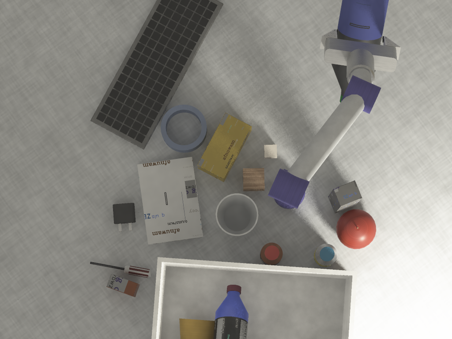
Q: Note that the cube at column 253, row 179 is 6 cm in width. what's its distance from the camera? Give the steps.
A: Real size = 6.0 cm (your figure)
Endpoints: (243, 179), (264, 179)
Size in pixels = 264 - 243 = 21 px
Focal length ~ 1700 px
Distance = focal length * real size / size in pixels = 1700 * 6.0 / 21 = 485.7 cm
